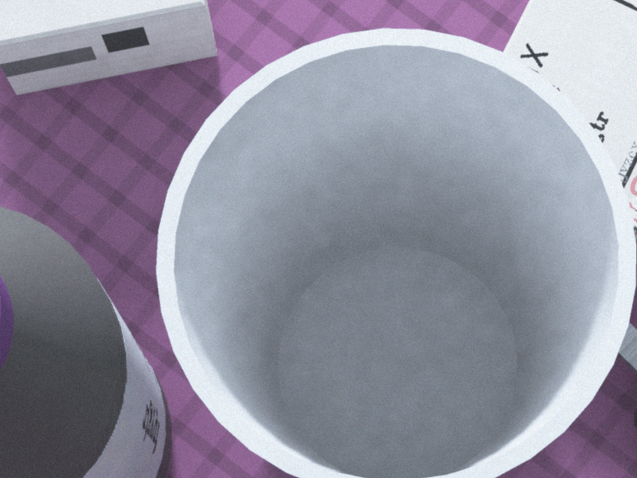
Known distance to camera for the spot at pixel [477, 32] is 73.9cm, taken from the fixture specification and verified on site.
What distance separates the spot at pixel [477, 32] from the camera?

73.9cm

